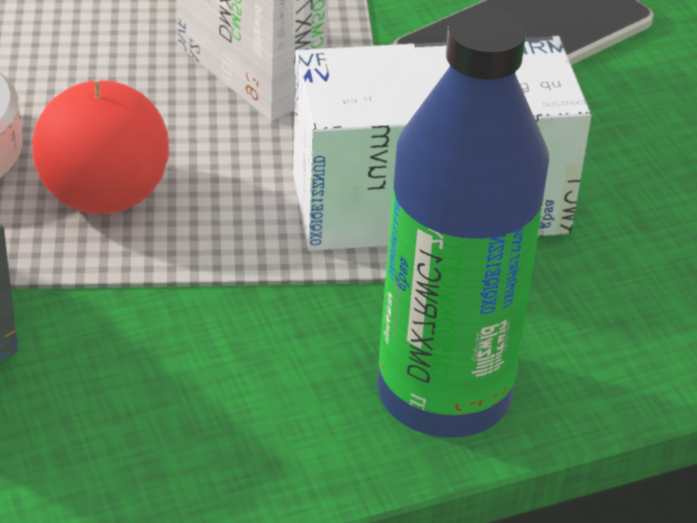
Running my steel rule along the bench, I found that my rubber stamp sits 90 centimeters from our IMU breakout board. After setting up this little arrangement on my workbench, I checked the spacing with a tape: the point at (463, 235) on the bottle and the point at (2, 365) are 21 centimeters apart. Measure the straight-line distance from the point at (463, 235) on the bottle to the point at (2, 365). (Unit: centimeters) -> 21
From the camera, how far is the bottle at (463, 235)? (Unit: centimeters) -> 62
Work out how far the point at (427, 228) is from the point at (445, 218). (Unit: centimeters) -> 1
